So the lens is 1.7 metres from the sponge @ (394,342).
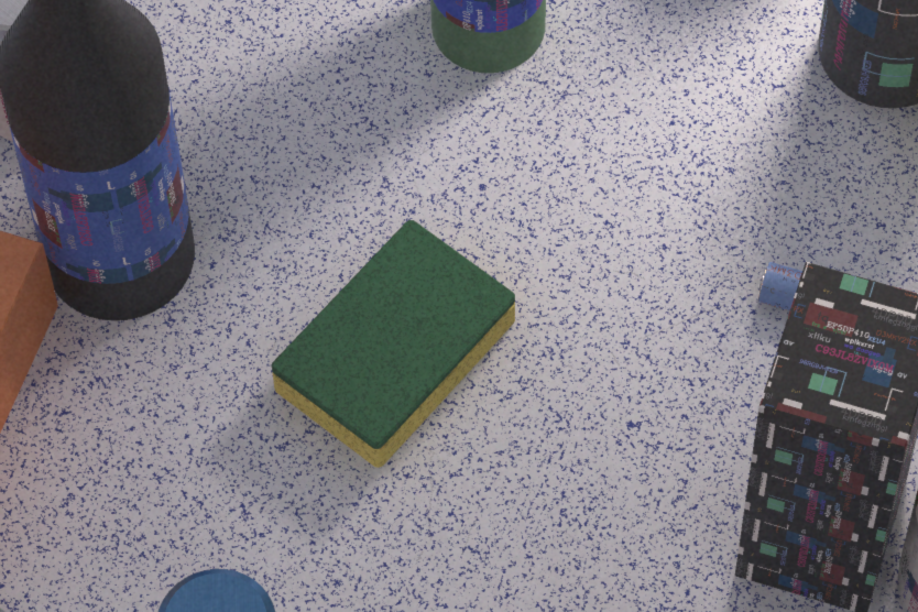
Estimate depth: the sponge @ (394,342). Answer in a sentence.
In camera coordinates, the sponge @ (394,342) has a depth of 1.7 metres.
